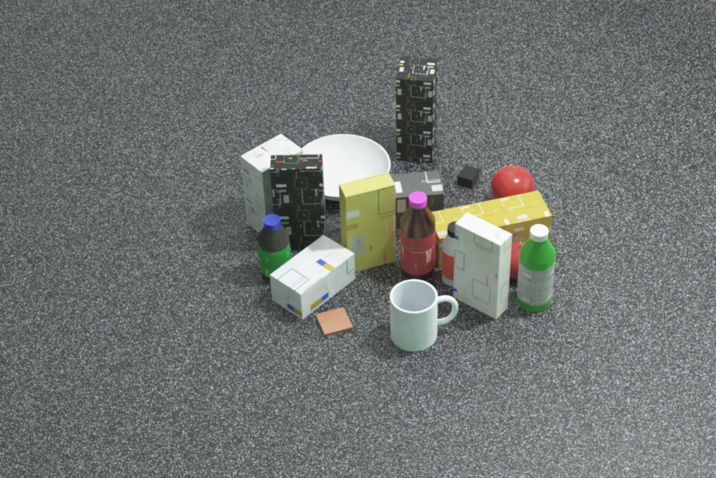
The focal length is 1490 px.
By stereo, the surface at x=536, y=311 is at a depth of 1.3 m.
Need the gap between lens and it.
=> 1.3 m
